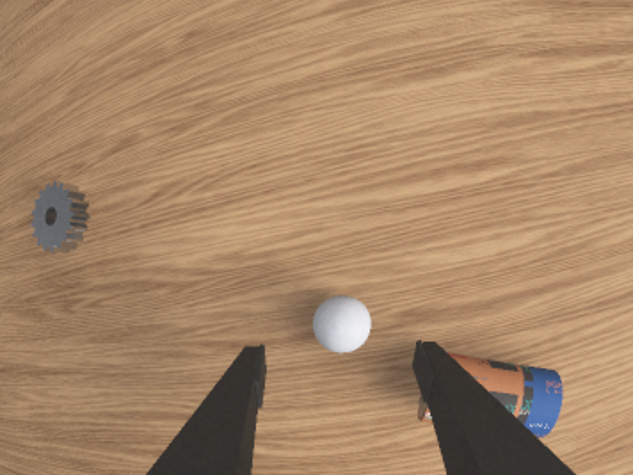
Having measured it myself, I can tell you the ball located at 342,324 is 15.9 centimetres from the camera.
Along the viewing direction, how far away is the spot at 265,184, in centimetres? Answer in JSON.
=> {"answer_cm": 19.7}
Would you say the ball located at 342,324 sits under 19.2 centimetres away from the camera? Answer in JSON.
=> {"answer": true}
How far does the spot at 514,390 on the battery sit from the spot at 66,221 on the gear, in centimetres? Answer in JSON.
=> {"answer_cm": 26}
